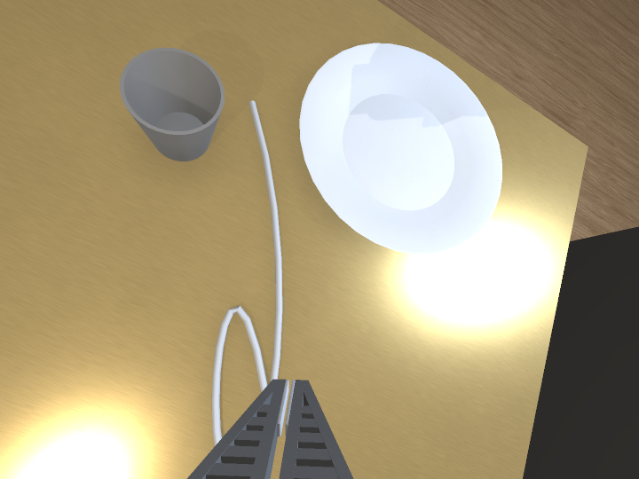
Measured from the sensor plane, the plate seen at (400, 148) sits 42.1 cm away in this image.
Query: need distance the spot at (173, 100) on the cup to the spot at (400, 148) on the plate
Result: 25.6 cm
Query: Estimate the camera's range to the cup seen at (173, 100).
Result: 33.4 cm
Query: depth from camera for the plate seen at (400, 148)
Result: 42.1 cm
